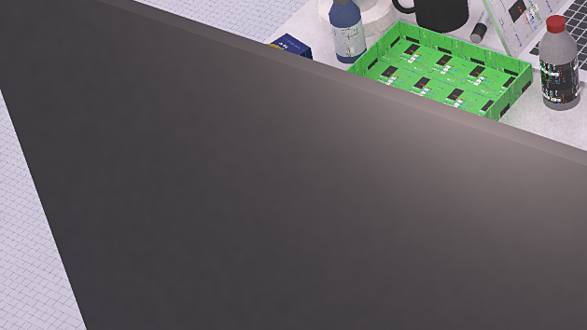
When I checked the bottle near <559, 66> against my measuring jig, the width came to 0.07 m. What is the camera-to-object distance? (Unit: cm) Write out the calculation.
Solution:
Actual size = 7.0 cm (given)
Edges: (539, 64), (576, 61)
Size in the image = √((576 - 539)² + (64 - 61)²) = 37 px
Focal length ≈ 1590 px
Depth = focal length × actual size / size in the image = 1590 × 7.0 / 37 = 300.8 cm
